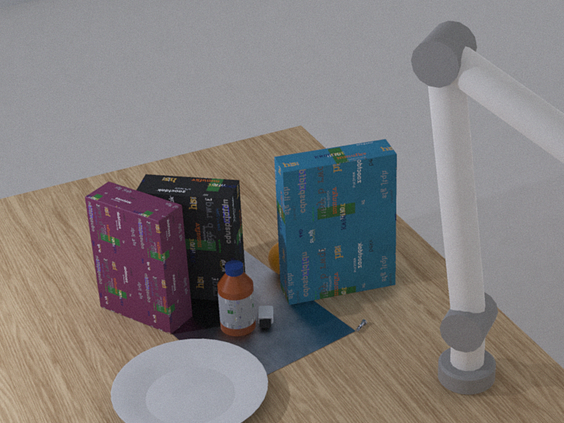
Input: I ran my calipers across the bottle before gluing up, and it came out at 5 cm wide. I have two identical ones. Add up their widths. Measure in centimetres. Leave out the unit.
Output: 10
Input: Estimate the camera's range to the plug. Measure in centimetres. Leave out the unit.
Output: 173
